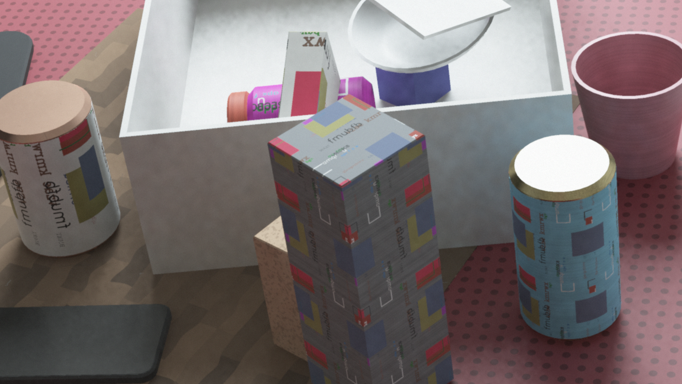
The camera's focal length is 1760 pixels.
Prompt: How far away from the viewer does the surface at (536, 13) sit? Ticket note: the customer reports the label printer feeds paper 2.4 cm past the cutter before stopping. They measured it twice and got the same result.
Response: 144.9 cm.

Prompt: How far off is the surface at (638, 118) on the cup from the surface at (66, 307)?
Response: Roughly 41.6 cm.

